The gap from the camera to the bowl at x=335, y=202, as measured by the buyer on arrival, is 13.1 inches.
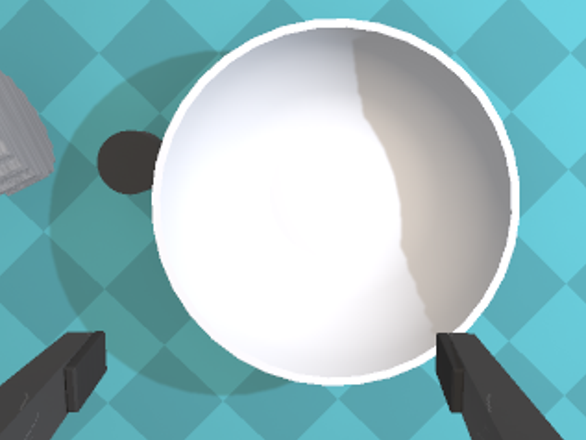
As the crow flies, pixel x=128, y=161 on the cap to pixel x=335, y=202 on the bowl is 4.1 inches.
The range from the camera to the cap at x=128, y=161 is 12.4 inches.
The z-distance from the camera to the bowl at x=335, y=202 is 13.1 inches.
